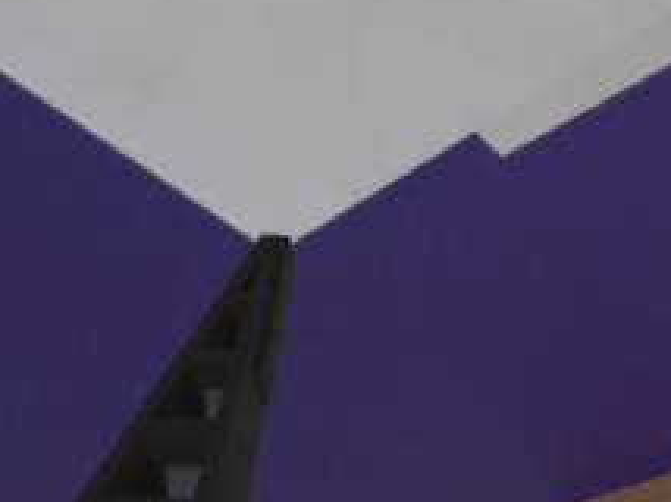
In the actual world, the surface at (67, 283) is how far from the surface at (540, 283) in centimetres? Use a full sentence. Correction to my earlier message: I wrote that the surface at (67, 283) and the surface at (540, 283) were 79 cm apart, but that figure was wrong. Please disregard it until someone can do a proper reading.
Taking depth into account, the surface at (67, 283) and the surface at (540, 283) are 113 cm apart.
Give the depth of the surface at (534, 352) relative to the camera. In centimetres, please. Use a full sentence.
The surface at (534, 352) sits 234 cm from the camera.
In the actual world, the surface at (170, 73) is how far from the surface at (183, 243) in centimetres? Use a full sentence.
The 3D distance between the surface at (170, 73) and the surface at (183, 243) comes to 165 cm.
